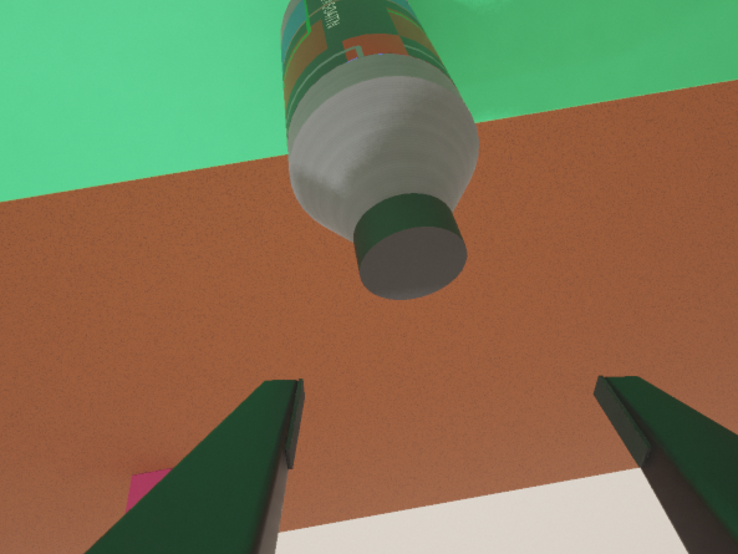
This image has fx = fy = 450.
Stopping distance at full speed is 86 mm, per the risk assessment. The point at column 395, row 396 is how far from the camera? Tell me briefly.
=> 2158 mm or so.
